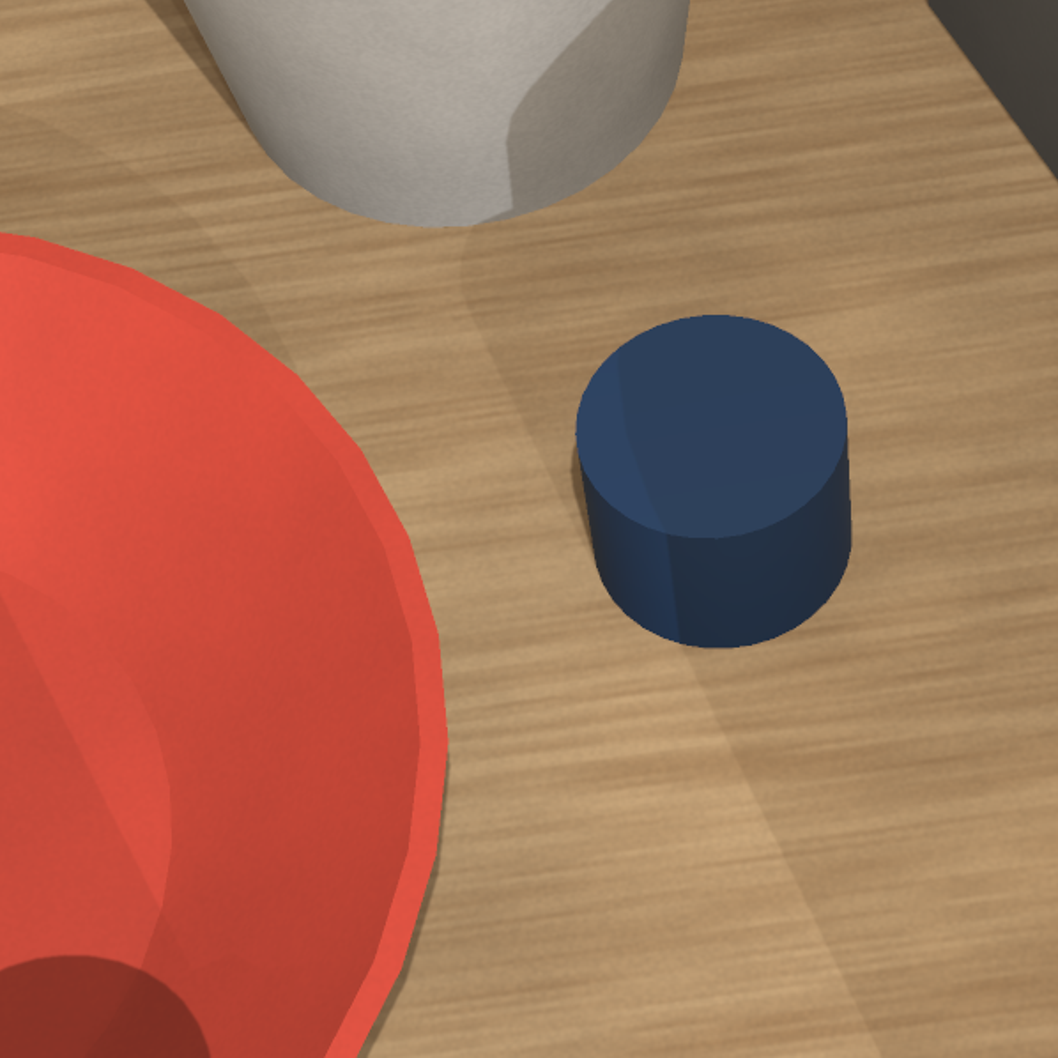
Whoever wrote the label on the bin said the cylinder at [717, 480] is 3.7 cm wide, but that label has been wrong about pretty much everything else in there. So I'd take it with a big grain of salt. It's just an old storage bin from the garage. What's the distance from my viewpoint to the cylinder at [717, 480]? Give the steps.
Actual span: about 2.9 cm
Endpoints: (586, 500), (847, 463)
Apparent span = sqrt((847 - 586)^2 + (500 - 463)^2) = 264 px
Focal length: about 3390 px
Depth = focal length * actual span / apparent span = 3390 * 2.9 / 264 = 37.2 cm
